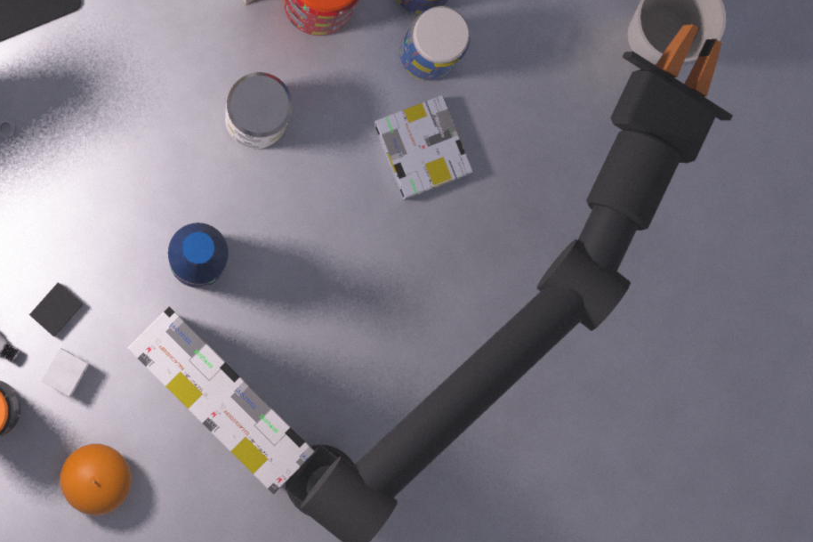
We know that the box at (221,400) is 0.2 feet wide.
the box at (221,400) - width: 0.2 feet
